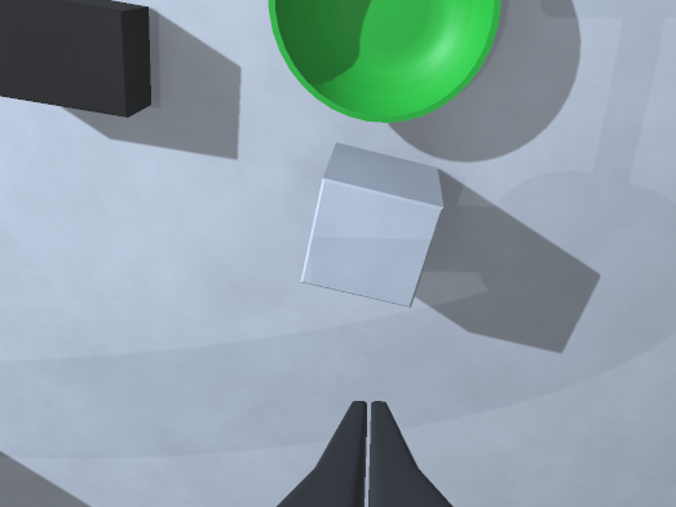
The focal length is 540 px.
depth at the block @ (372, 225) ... 25 centimetres.
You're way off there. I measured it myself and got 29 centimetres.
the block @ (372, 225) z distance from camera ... 29 centimetres.
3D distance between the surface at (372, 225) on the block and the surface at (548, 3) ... 16 centimetres.
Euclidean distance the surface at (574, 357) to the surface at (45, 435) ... 44 centimetres.
